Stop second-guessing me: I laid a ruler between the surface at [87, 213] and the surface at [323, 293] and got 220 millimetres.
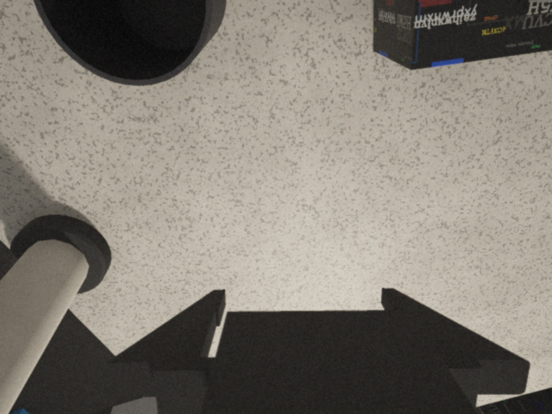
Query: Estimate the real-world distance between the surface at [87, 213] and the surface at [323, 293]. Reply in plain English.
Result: I get 220 millimetres.
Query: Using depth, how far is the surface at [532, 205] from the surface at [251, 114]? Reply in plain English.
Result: It comes to 252 millimetres.
